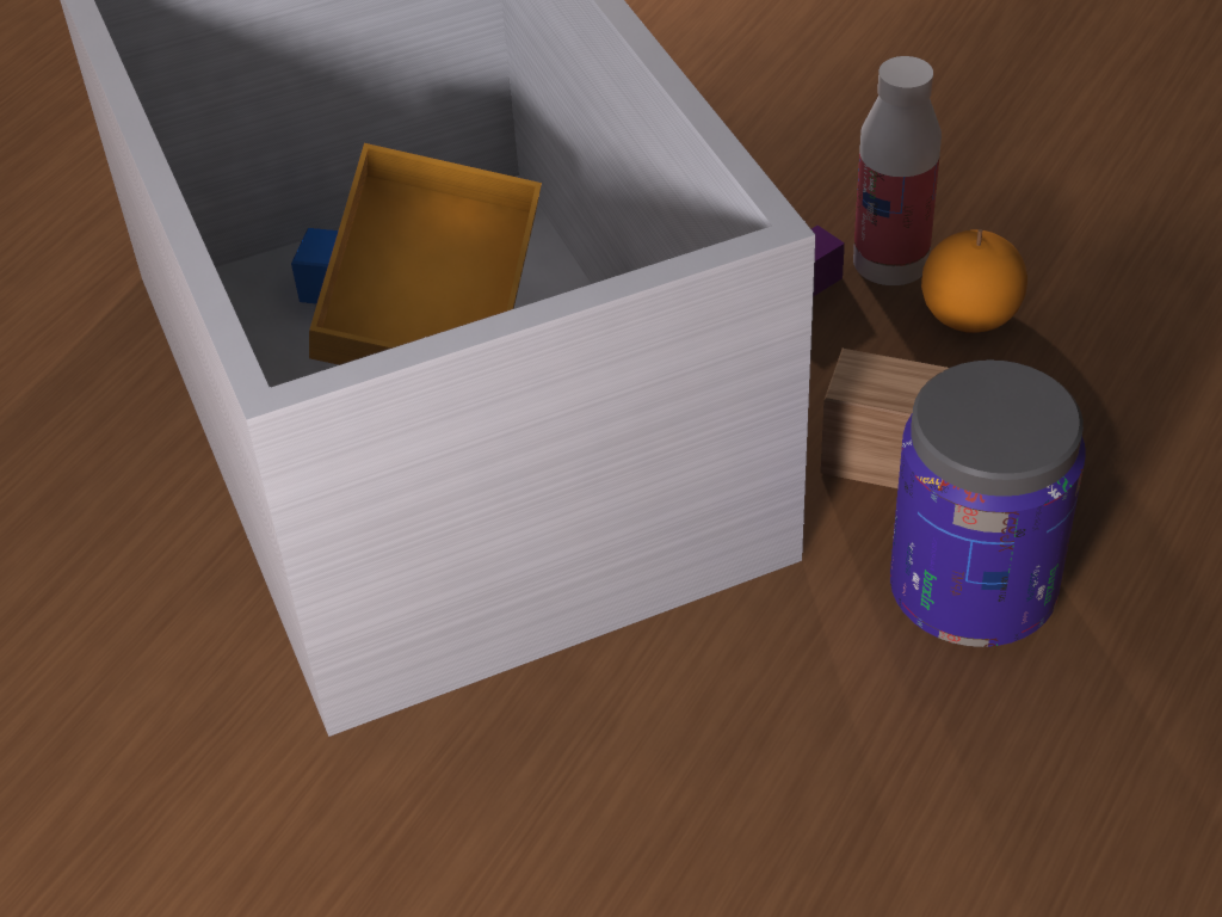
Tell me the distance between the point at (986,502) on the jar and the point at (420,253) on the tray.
In the real scene, the point at (986,502) on the jar and the point at (420,253) on the tray are separated by 33.9cm, point to point.
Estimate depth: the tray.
The tray sits 102.6cm from the camera.
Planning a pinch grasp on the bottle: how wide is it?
The true width of the bottle is 4.5cm.
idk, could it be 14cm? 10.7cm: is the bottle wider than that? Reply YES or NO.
NO.
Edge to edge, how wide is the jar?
The jar has a width of 8.2cm.
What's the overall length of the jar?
The longest visible dimension of the jar is 14.3cm.
